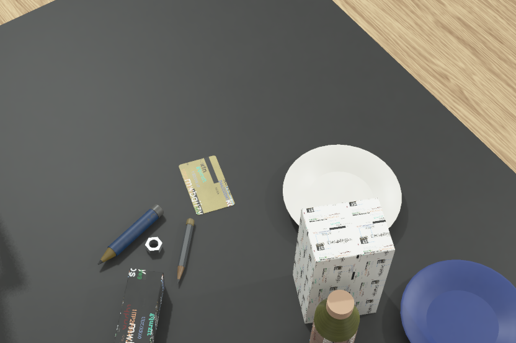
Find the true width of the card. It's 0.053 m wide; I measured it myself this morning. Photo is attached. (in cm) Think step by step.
Actual size ≈ 5.3 cm (given)
No estimate is needed, so the answer is 5.3 cm.
